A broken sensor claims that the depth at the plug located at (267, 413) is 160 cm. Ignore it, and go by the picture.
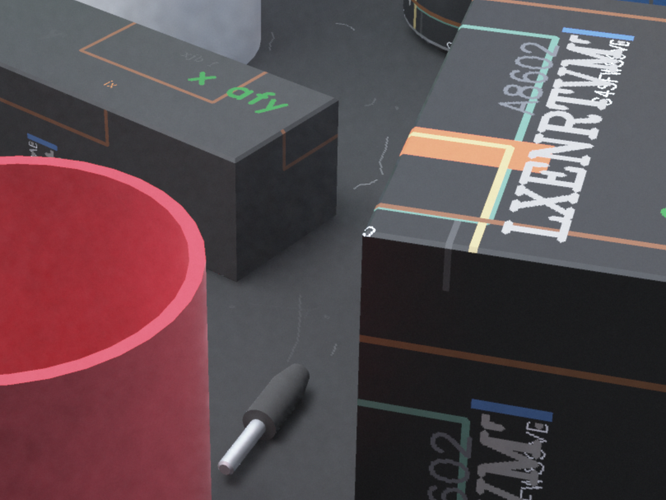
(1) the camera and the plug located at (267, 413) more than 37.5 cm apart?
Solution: yep
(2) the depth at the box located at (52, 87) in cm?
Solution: 51.5 cm
